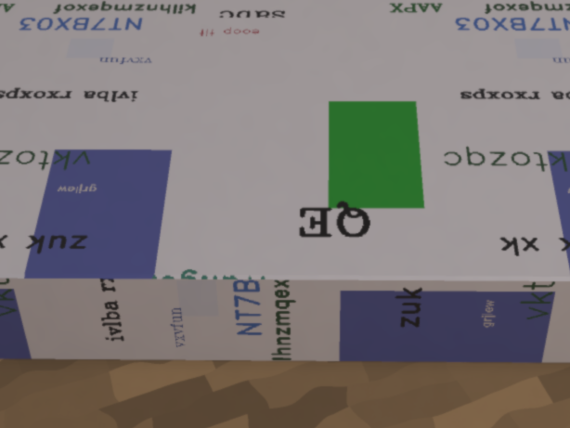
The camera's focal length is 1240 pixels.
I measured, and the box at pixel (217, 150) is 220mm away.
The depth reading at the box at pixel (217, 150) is 220mm.
